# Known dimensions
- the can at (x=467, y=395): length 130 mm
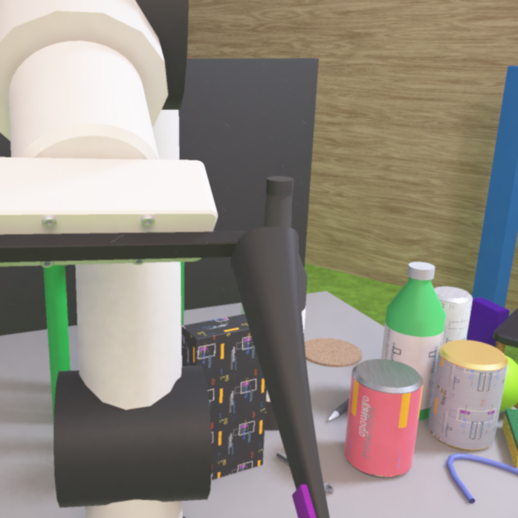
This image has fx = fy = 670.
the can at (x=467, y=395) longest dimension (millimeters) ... 130
